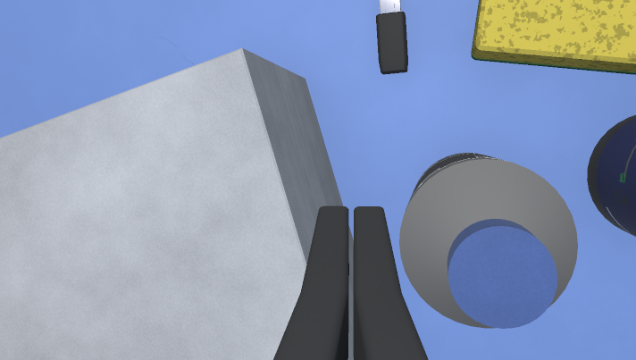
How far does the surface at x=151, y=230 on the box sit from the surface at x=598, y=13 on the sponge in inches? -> 9.2
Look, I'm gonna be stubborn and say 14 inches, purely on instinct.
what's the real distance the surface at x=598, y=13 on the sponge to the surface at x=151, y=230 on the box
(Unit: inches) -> 9.2
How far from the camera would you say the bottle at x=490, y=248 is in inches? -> 5.2
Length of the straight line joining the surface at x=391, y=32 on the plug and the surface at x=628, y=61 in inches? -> 4.7
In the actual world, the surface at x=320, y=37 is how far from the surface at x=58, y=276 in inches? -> 7.5
